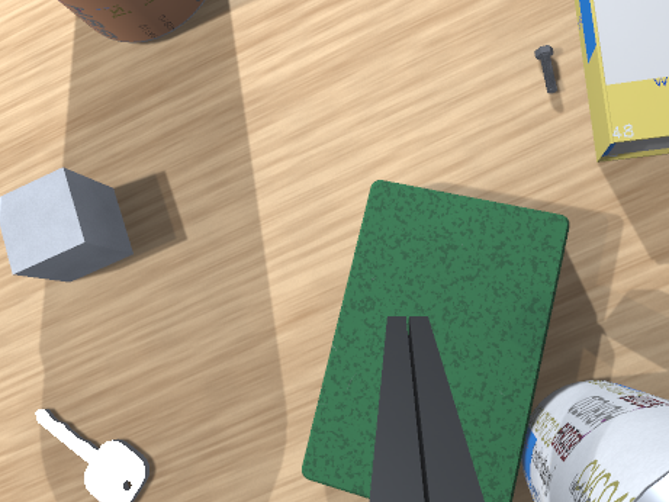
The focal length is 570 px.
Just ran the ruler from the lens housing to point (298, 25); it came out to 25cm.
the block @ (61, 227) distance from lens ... 22.4cm
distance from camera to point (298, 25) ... 25cm
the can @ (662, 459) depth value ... 8.7cm
